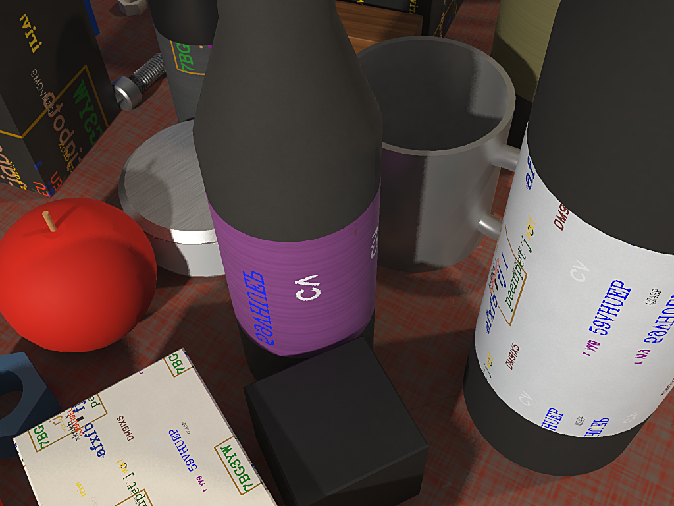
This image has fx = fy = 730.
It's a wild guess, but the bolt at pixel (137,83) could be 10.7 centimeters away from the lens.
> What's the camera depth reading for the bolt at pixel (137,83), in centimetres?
43.5 centimeters
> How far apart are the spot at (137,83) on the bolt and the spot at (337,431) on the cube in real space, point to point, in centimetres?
27 centimeters
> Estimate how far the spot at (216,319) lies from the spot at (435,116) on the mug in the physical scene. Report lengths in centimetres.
15.4 centimeters
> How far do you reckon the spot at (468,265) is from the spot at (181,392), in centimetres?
16.8 centimeters
